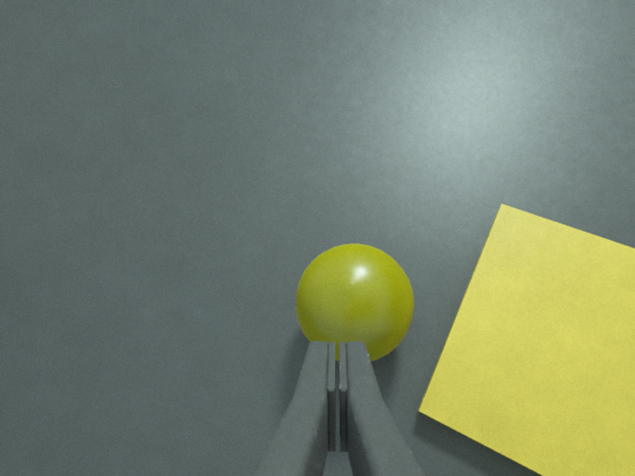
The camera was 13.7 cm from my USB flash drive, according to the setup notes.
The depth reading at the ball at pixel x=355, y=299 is 15.3 cm.
